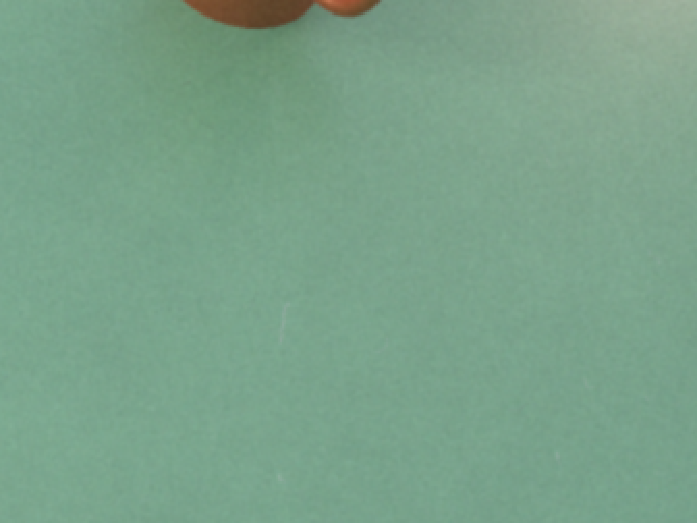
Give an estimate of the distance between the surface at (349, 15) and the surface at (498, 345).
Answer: 6.2 inches
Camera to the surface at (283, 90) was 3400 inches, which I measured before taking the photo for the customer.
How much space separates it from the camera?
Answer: That 3400 inches doesn't fit this picture. I'd estimate 47.9 inches.
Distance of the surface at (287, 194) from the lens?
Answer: 46.6 inches
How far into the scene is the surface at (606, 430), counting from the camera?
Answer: 45.3 inches
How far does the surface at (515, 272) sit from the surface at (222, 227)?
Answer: 4.9 inches
